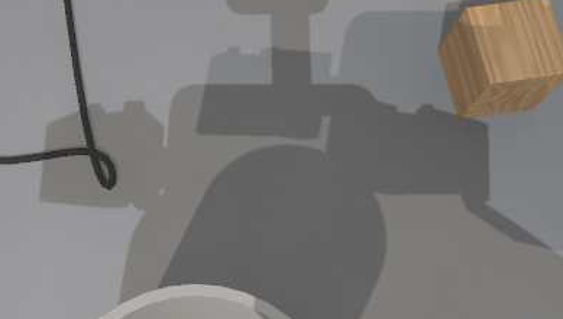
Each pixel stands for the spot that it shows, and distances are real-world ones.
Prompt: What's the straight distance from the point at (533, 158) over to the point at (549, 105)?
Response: 2.7 centimetres.

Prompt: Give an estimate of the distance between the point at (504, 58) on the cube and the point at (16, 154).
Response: 20 centimetres.

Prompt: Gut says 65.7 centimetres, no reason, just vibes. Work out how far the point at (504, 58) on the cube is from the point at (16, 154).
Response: 20 centimetres.

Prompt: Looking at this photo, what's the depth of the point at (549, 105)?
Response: 31.8 centimetres.

